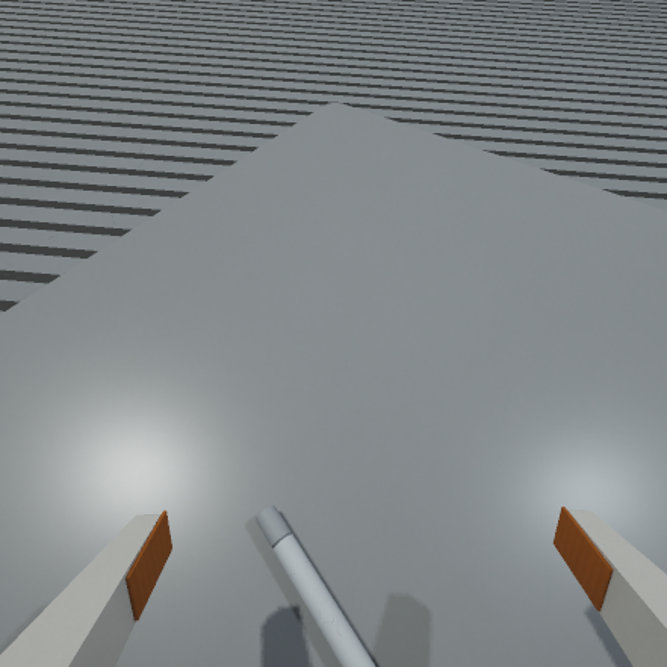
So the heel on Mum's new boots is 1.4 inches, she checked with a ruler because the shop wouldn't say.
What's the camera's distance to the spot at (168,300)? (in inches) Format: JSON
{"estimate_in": 9.2}
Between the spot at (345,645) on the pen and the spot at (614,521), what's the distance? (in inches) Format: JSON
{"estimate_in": 4.8}
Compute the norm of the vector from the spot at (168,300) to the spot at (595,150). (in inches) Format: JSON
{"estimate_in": 14.6}
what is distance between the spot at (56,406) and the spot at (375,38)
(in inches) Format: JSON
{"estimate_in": 21}
